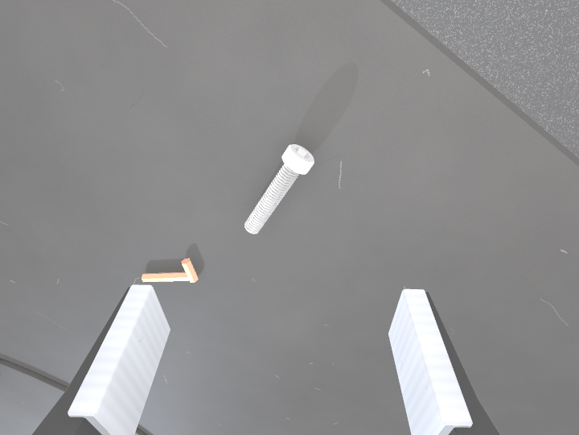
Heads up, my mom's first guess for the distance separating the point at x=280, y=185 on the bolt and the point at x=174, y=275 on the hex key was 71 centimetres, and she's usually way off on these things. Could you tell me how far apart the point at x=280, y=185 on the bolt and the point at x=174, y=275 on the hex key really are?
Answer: ~9.2 centimetres
